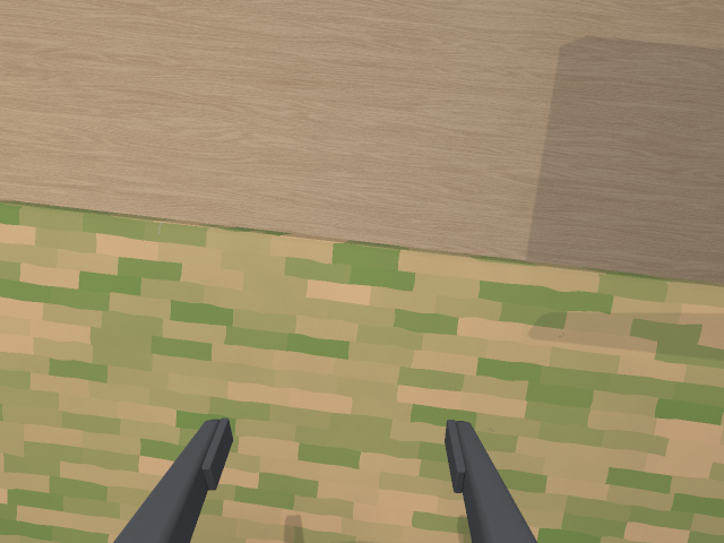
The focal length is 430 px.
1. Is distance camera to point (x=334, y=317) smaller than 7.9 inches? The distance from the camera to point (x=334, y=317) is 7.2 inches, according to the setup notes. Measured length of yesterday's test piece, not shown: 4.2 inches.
Yes.
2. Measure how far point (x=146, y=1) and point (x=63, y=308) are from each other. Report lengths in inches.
44 inches.
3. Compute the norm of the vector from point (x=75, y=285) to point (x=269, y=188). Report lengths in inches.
35.3 inches.
